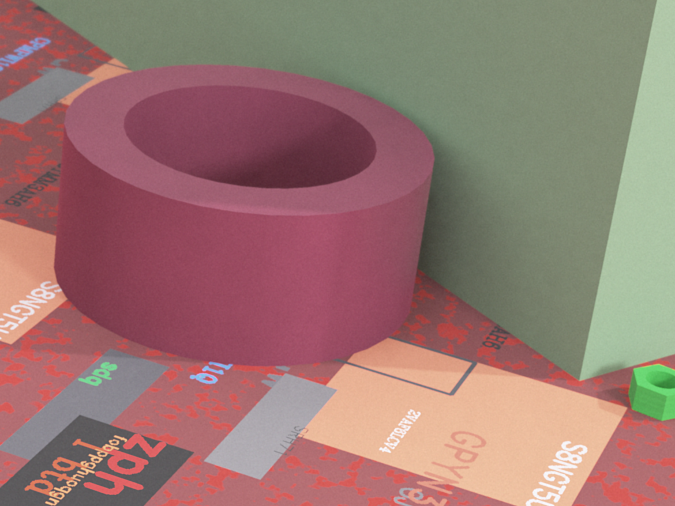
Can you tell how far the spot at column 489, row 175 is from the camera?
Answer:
24.3 in
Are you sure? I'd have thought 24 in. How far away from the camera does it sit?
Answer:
24.3 in
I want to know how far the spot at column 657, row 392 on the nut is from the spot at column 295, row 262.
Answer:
4.3 in
